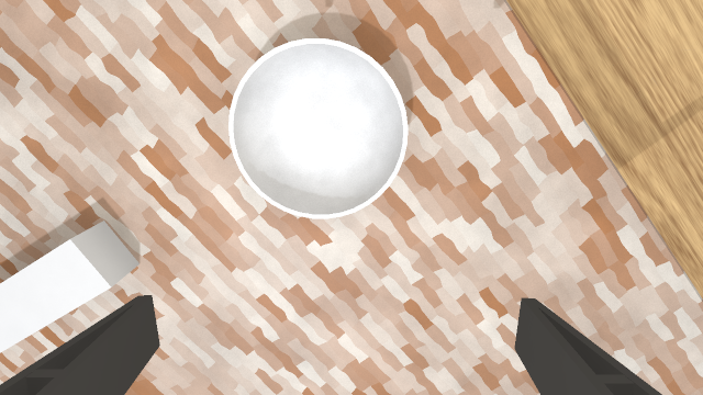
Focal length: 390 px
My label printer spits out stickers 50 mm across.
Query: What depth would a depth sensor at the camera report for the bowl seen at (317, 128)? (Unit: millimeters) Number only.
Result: 267
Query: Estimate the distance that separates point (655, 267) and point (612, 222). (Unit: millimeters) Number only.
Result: 53
